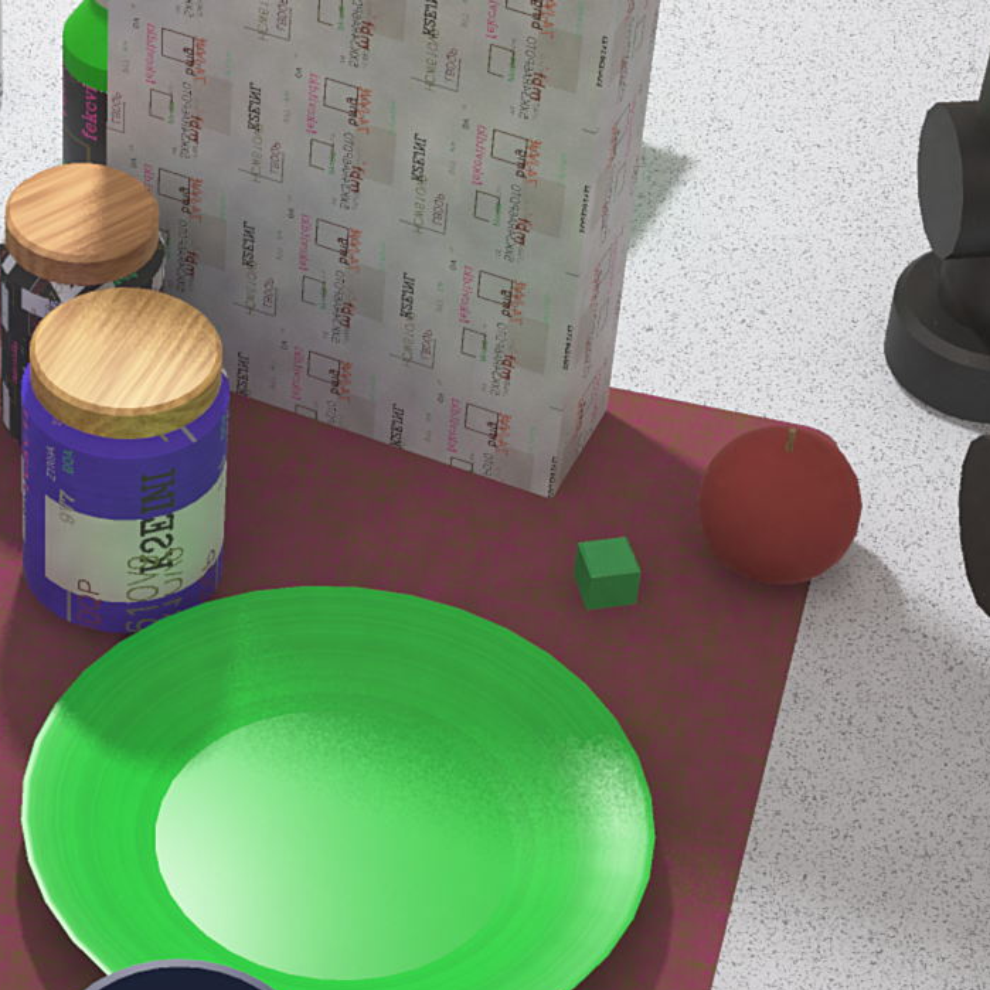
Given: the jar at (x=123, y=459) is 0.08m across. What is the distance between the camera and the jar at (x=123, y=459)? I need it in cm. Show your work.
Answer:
Actual span = 8.0 cm (as stated)
Edge pixels: (23, 460), (225, 460)
Apparent span = 225 - 23 = 202 px
Focal length ≈ 3960 px
Distance = focal length × actual span / apparent span = 3960 × 8.0 / 202 = 156.8 cm
